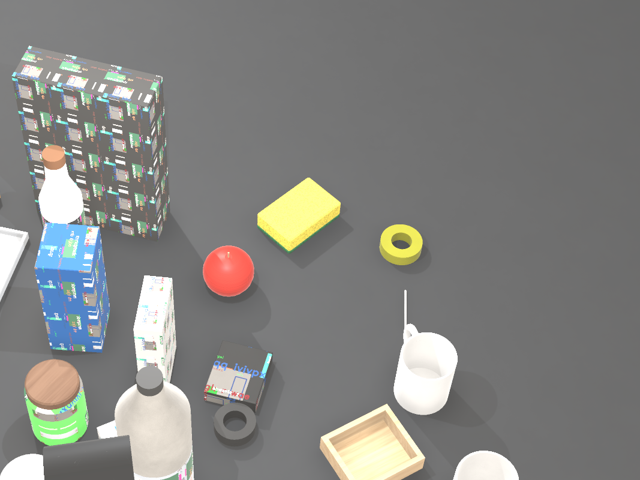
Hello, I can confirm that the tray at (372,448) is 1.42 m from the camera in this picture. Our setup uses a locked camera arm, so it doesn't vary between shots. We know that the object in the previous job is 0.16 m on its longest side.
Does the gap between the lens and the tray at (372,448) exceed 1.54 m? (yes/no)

no

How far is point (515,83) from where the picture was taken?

1.79 m

